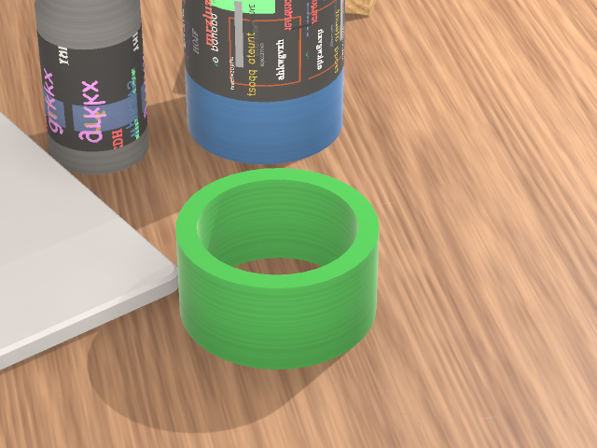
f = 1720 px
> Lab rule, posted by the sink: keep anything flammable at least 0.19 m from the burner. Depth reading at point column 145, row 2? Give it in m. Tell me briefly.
Seen from the camera, point column 145, row 2 lies at a depth of 1.085 m.
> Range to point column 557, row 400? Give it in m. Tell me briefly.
Point column 557, row 400 is at a depth of 0.784 m.
